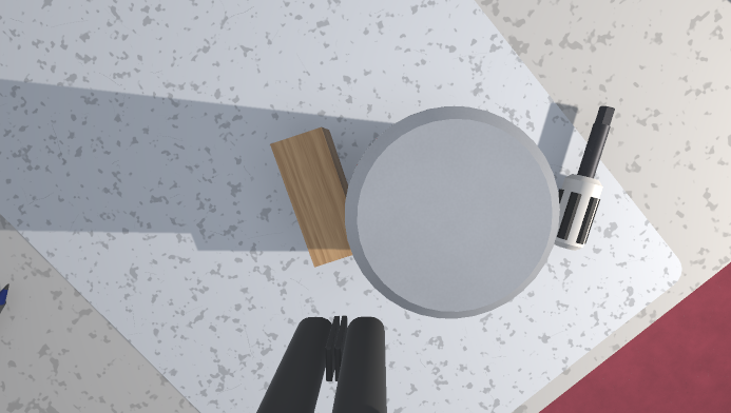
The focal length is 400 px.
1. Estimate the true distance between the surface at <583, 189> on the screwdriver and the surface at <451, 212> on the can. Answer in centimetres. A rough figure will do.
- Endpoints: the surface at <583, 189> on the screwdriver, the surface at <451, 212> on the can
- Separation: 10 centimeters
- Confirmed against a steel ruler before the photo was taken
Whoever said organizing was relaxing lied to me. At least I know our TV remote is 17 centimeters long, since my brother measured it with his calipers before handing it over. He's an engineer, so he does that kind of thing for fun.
10 centimeters
